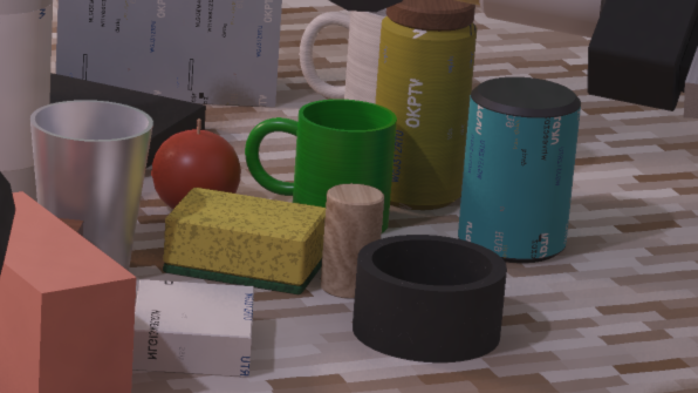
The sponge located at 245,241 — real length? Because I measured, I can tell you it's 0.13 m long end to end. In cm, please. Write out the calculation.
True size = 13.0 cm (from the question)
So the length is 13.0 cm.
